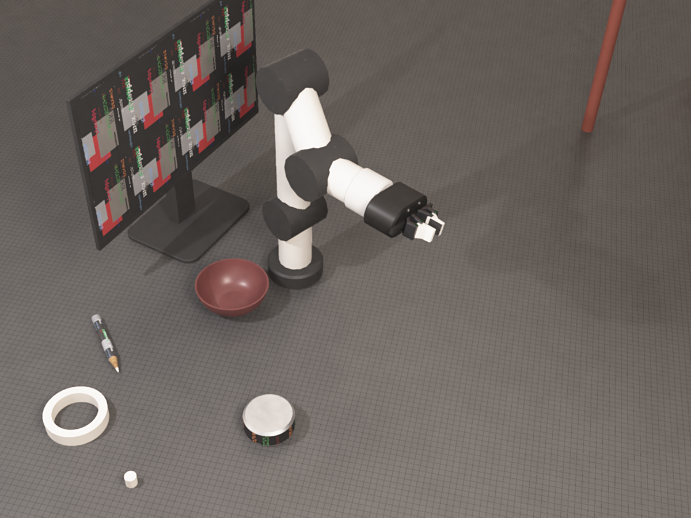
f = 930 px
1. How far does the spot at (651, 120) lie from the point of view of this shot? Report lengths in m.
2.22 m
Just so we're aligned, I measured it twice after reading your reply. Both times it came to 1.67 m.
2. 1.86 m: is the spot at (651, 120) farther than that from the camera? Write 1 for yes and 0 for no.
0
